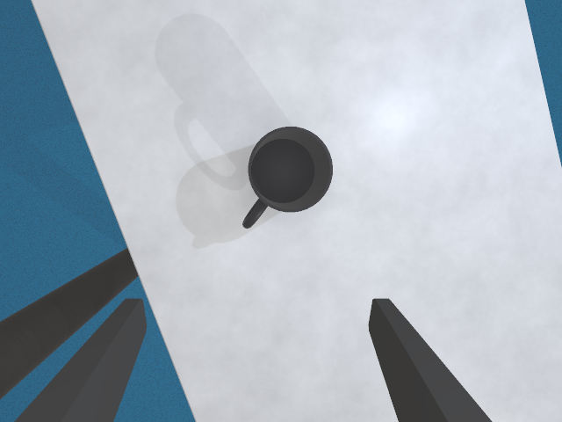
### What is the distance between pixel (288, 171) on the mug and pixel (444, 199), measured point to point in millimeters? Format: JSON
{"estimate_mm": 211}

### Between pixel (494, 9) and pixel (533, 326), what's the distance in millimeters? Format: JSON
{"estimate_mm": 429}

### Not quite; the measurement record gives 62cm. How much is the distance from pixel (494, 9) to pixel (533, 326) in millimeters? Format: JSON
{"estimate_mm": 620}

